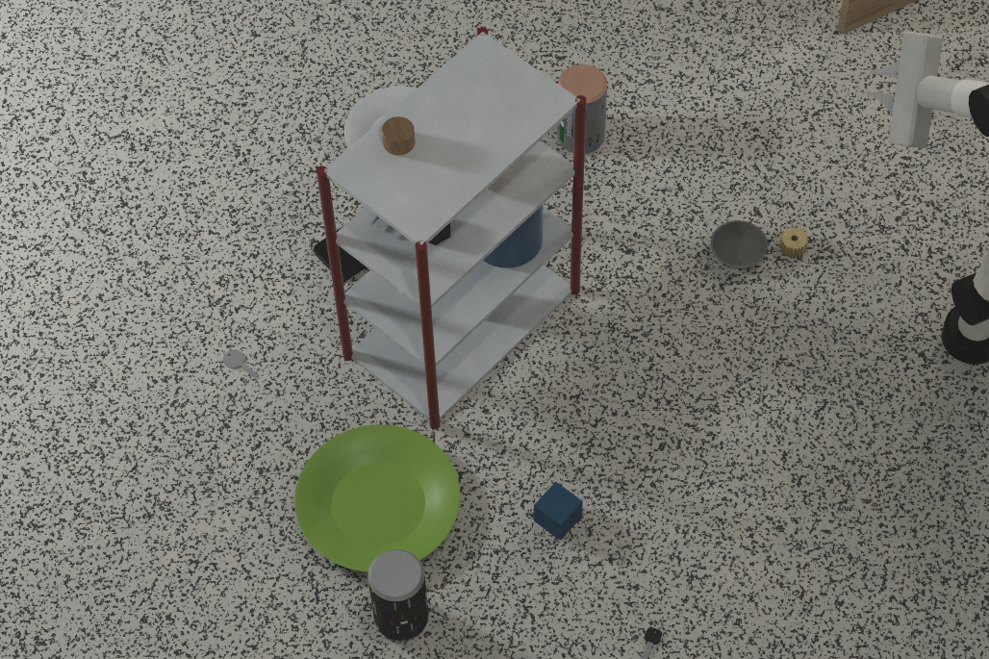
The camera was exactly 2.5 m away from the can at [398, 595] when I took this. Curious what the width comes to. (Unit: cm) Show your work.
Distance from the camera ≈ 250.0 cm, as given
Opposite edges: (371, 598), (426, 591)
Apparent size = sqrt((426 - 371)^2 + (598 - 591)^2) = 55 px
Focal length ≈ 2170 px
Actual size = distance from the camera * apparent size / focal length = 250.0 * 55 / 2170 = 6.3 cm
